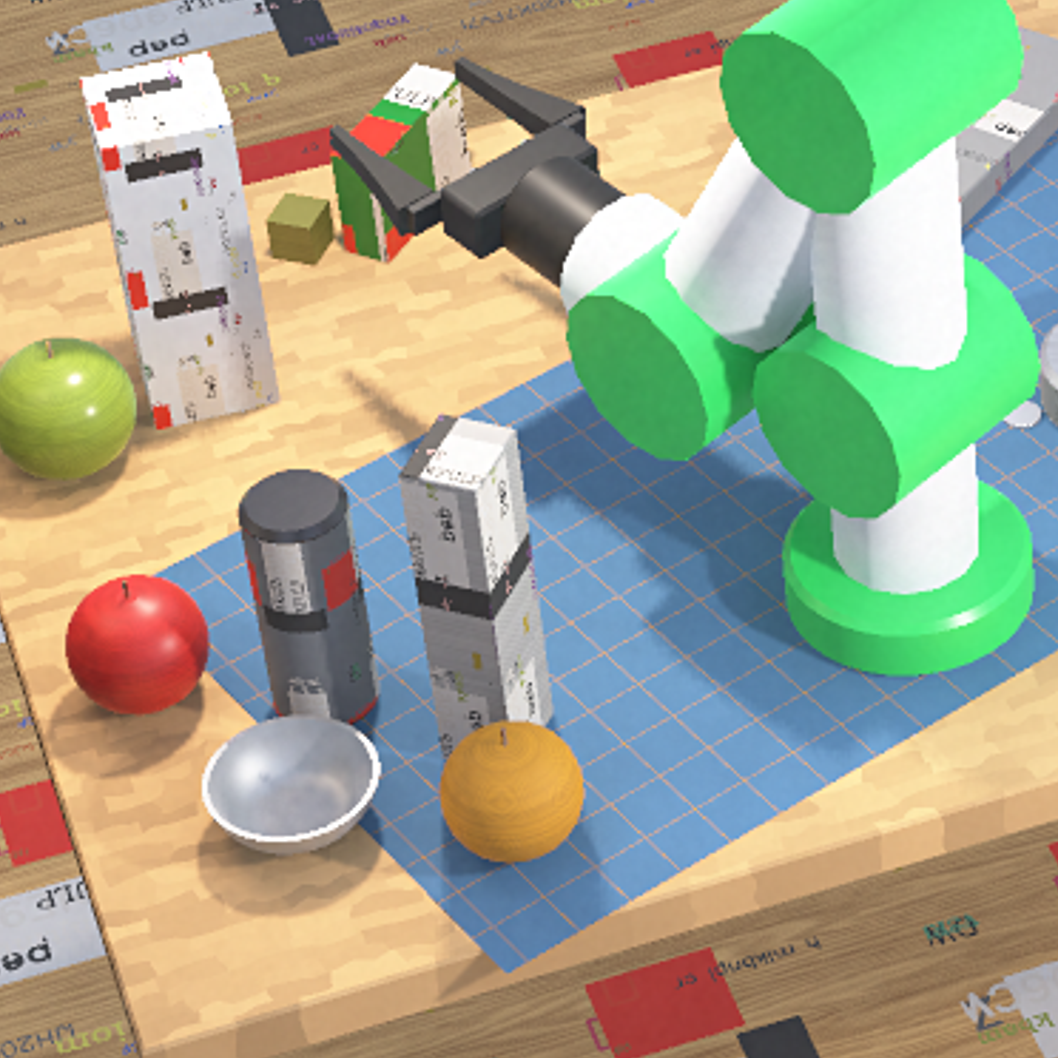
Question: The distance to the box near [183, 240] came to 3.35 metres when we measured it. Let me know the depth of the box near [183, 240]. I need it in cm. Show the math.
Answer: Depth ≈ 335.0 cm (given)
No estimate is needed, so the answer is 335.0 cm.
